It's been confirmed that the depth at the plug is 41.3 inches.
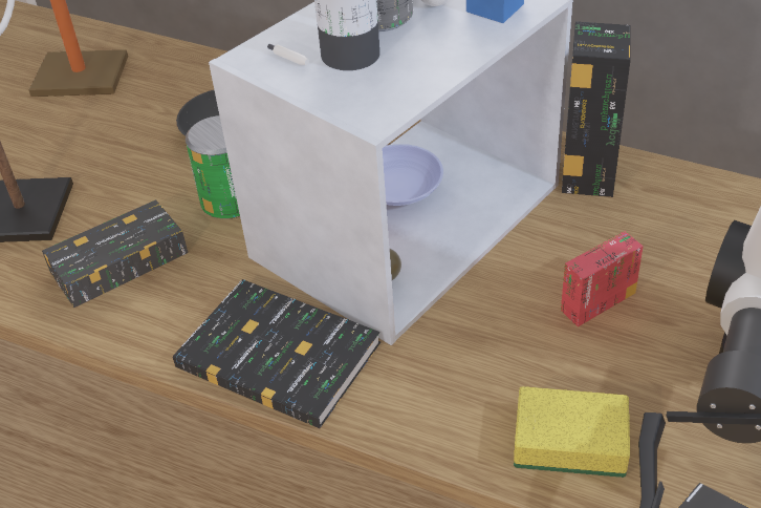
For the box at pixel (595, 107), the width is 2.7 inches.
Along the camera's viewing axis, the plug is 41.3 inches out.
